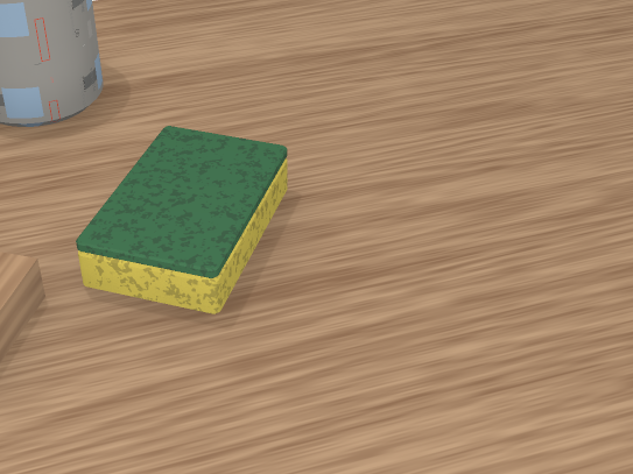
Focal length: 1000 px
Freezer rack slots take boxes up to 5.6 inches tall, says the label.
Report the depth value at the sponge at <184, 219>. 19.4 inches
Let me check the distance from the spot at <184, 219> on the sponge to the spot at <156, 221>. 0.5 inches
